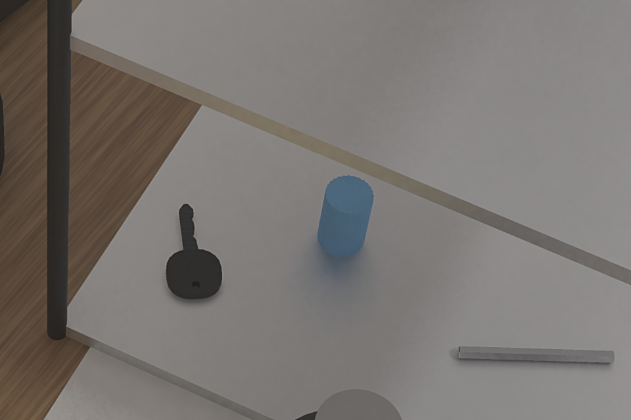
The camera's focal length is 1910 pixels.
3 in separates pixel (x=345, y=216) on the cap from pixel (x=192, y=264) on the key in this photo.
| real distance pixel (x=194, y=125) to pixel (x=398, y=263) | 5 in |
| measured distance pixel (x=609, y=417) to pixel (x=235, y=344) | 7 in |
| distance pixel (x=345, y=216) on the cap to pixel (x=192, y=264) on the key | 3 in |
